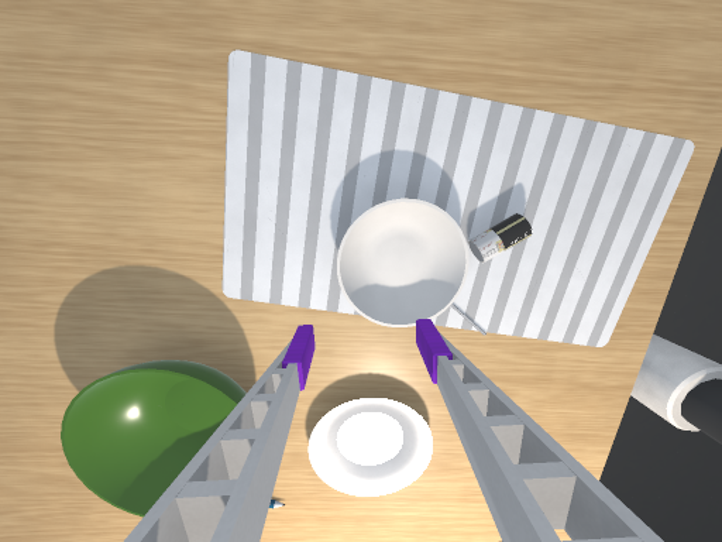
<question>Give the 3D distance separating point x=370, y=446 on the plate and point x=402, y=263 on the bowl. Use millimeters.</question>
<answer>Around 239 millimeters.</answer>
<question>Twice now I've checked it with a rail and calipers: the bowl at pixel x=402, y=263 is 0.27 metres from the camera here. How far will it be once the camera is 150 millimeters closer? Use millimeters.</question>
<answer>120 millimeters.</answer>
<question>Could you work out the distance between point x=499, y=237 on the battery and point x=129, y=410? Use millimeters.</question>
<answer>Around 427 millimeters.</answer>
